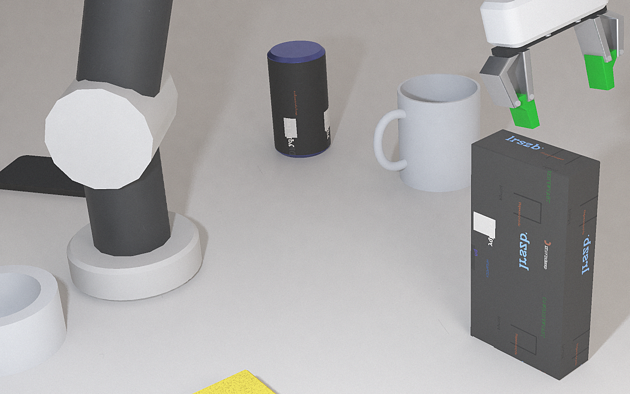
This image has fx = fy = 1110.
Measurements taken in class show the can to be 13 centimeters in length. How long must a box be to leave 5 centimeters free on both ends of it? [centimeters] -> 23 centimeters.
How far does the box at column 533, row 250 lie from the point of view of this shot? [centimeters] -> About 82.8 centimeters.
